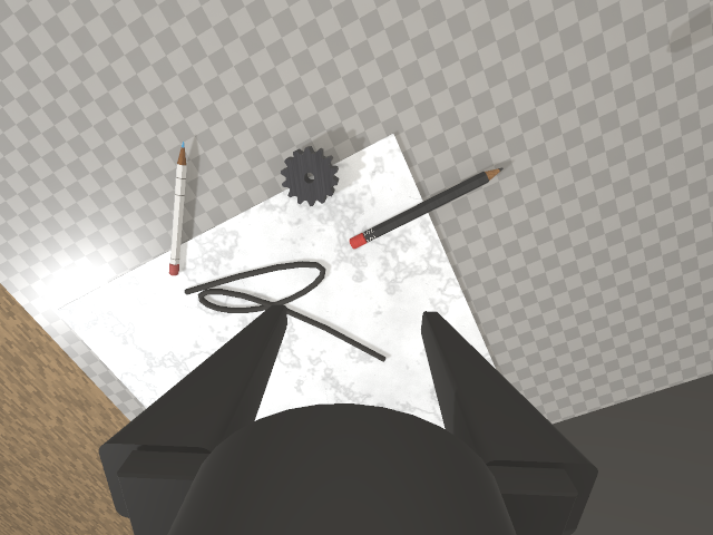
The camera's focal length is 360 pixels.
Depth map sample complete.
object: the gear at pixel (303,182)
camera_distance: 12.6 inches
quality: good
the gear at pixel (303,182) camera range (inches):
12.6
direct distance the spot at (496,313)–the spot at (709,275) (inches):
8.6
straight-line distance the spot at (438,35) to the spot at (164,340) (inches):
16.4
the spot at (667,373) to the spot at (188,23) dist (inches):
24.2
